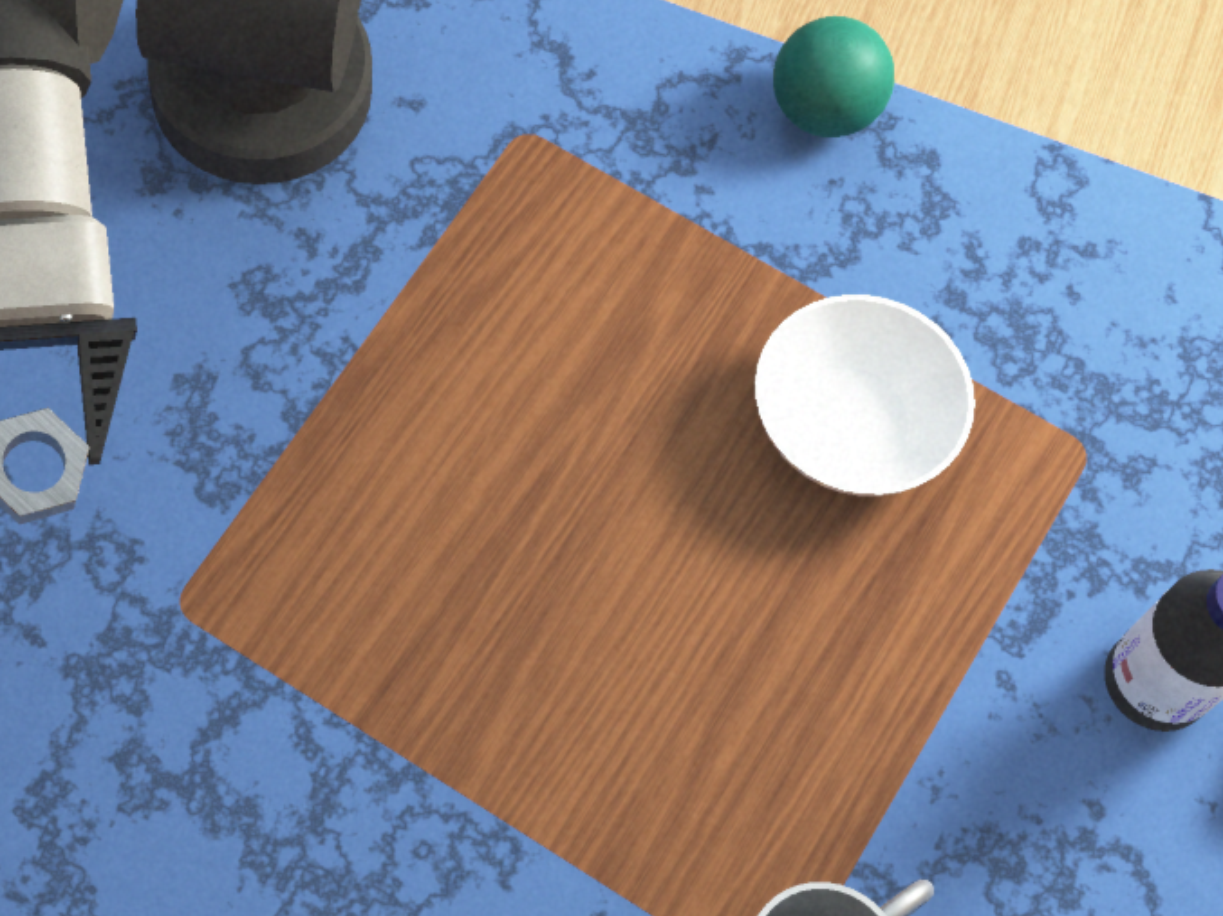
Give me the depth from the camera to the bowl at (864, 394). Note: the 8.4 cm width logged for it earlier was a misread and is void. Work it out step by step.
Real size ≈ 11.1 cm
Opposite edges: (757, 395), (972, 395)
Size in the image = 972 − 757 = 215 px
Focal length ≈ 2260 px
Distance from the camera = focal length × real size ÷ size in the image = 2260 × 11.1 ÷ 215 = 116.7 cm
